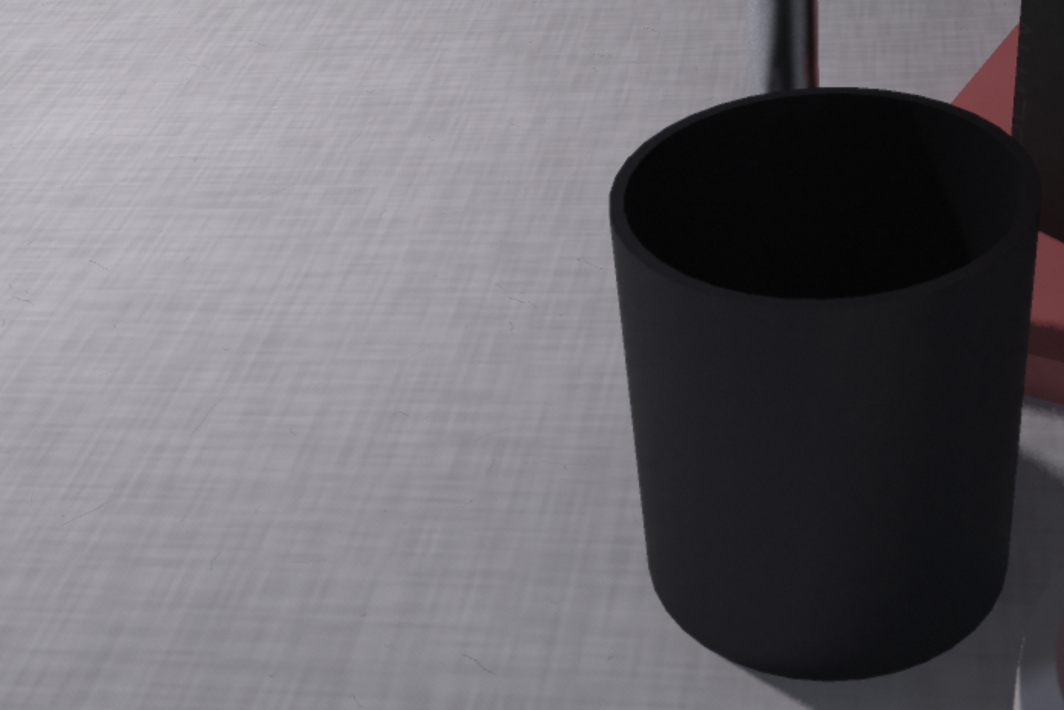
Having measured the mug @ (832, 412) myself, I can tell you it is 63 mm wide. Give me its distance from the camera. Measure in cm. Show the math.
Real size ~ 6.3 cm (as stated)
Endpoints: (629, 384), (1023, 384)
Apparent size = 1023 - 629 = 394 px
Focal length ~ 1530 px
Depth = focal length * real size / apparent size = 1530 * 6.3 / 394 = 24.5 cm
